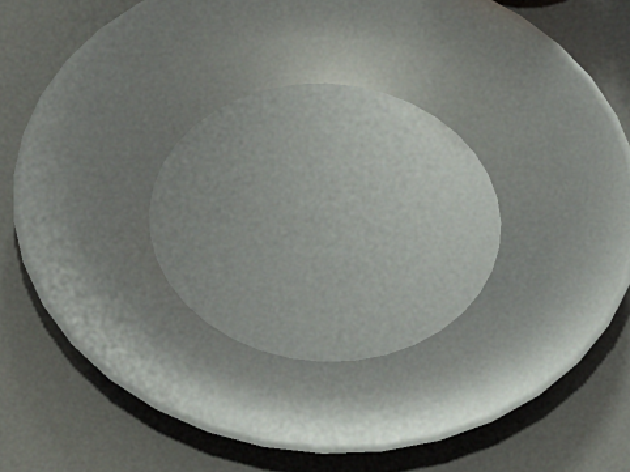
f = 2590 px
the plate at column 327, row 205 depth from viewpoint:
31 inches
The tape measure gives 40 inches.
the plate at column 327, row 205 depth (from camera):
40 inches
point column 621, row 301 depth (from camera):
39 inches
